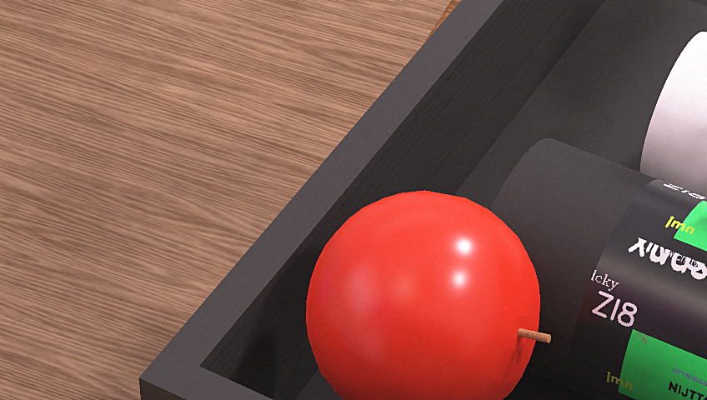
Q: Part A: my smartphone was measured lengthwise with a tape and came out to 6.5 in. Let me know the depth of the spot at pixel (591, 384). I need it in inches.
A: 27.5
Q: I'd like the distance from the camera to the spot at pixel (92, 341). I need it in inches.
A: 67.4
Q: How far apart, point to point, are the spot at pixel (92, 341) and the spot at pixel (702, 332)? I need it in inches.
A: 43
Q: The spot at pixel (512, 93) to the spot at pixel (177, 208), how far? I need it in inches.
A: 40.2
